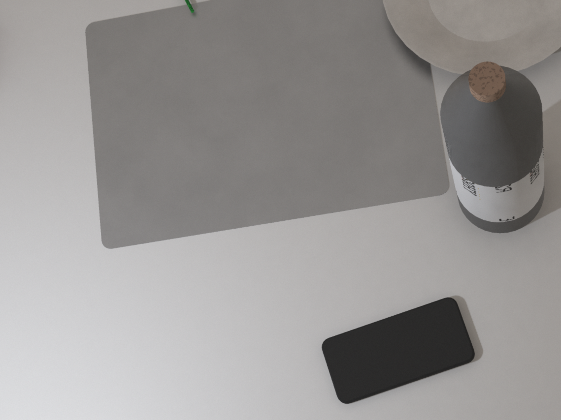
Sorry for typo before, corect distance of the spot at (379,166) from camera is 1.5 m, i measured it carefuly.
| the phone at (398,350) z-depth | 1.434 m |
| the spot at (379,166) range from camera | 1.5 m |
